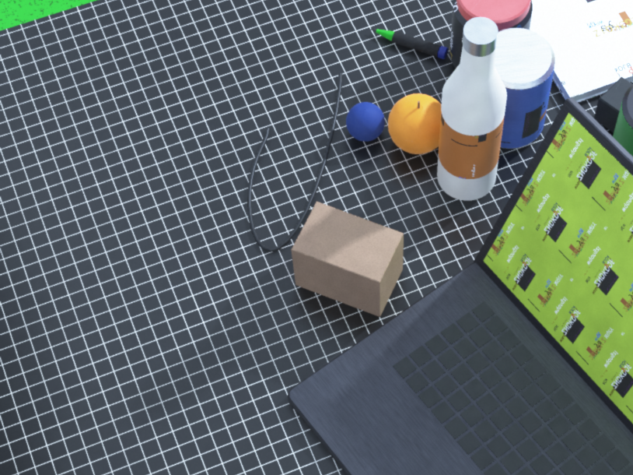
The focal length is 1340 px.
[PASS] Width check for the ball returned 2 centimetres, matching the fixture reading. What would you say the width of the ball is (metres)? 0.02 meters
